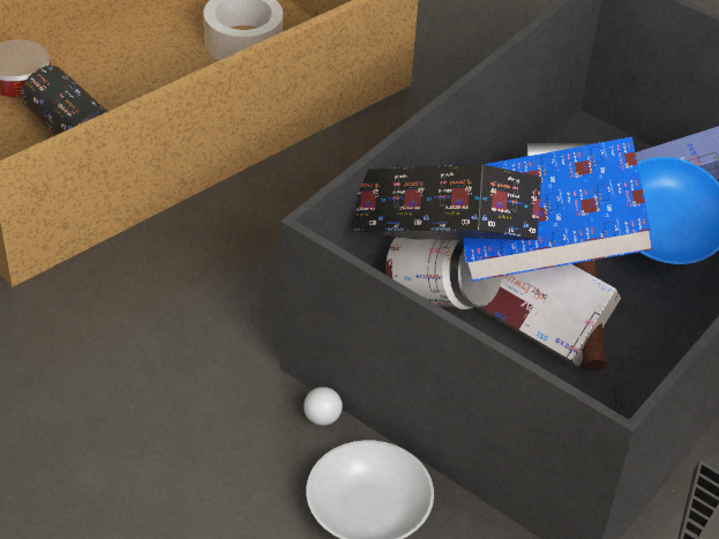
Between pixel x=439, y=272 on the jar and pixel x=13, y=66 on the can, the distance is 0.67 m.
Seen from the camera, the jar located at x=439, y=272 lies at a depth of 1.53 m.
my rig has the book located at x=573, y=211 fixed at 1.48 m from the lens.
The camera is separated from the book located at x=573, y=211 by 1.48 m.
